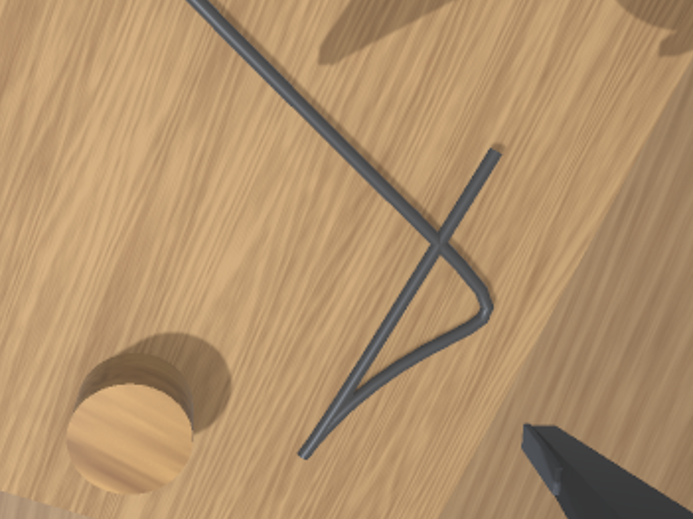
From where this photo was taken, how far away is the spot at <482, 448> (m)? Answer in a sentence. The z-distance from the camera to the spot at <482, 448> is 0.313 metres.
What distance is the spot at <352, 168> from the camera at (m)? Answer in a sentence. The depth of the spot at <352, 168> is 0.268 metres.
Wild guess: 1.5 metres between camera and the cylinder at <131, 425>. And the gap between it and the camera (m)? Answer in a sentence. The cylinder at <131, 425> has a depth from the camera of 0.254 metres.
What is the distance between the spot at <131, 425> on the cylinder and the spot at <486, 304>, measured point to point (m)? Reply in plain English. Straight-line distance, the spot at <131, 425> on the cylinder to the spot at <486, 304>: 0.134 metres.
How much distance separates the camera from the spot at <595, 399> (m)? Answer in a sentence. The distance between the lens and the spot at <595, 399> is 0.316 metres.
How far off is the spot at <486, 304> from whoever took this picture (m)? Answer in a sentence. The range from the camera to the spot at <486, 304> is 0.288 metres.
